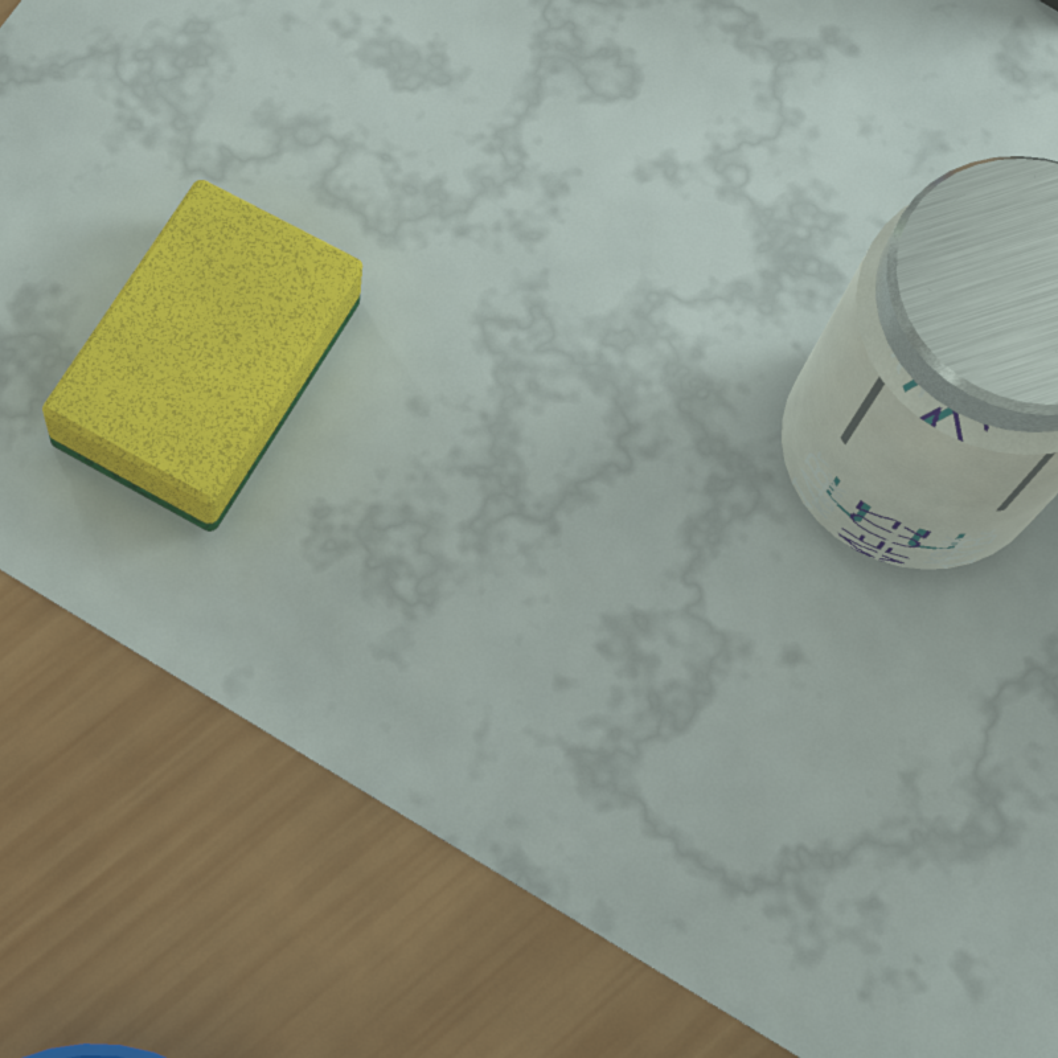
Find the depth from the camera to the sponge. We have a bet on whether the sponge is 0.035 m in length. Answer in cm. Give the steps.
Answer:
Real size ≈ 9.5 cm
Edges: (120, 482), (285, 222)
Apparent size = √((285 - 120)² + (482 - 222)²) = 308 px
Focal length ≈ 2120 px
Distance = focal length · real size / apparent size = 2120 · 9.5 / 308 = 65.4 cm
